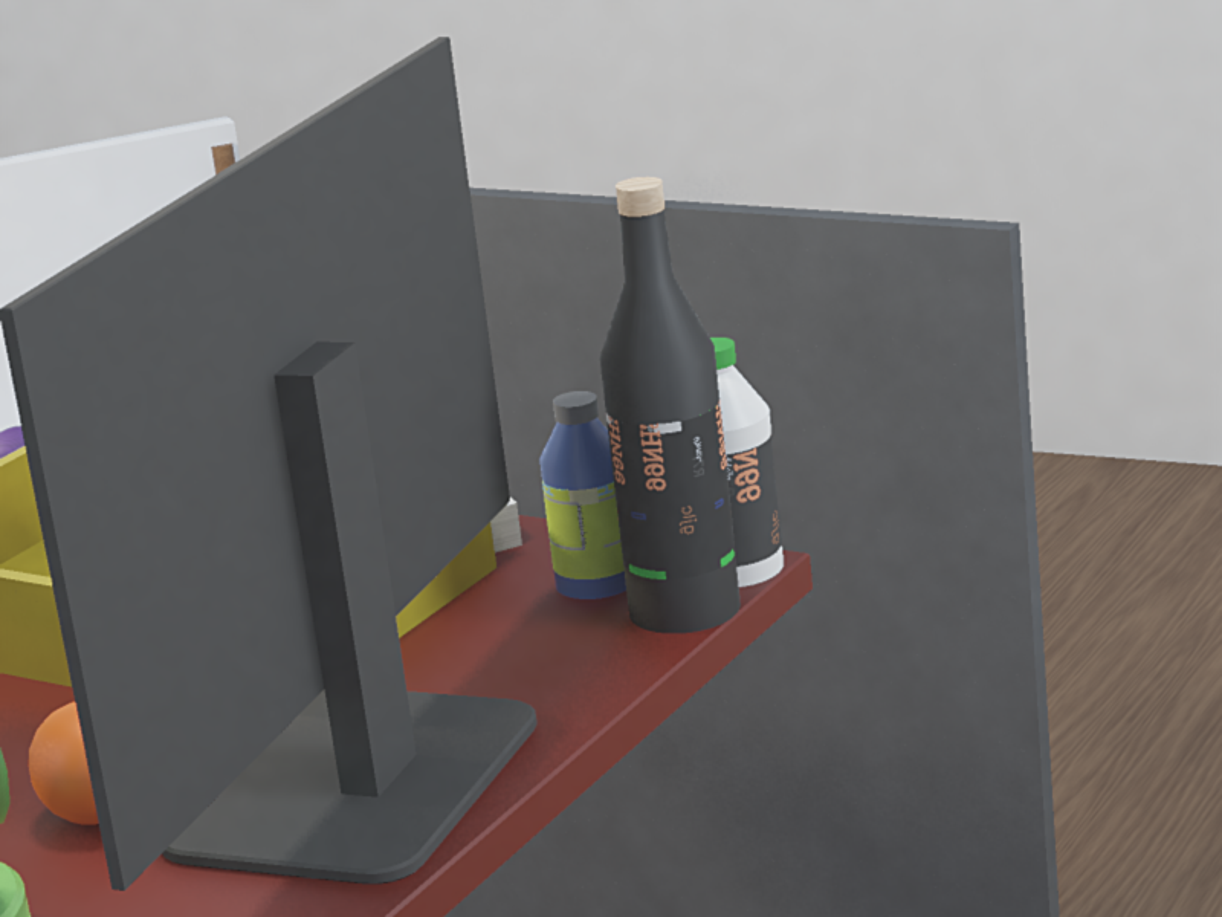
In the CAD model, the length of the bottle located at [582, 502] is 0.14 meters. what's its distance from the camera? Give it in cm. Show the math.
True size ≈ 14.0 cm, as given
Opposite edges: (567, 394), (591, 598)
Apparent size = √((591 − 567)² + (598 − 394)²) = 205 px
Focal length ≈ 2860 px
Distance = focal length × true size / apparent size = 2860 × 14.0 / 205 = 195.3 cm
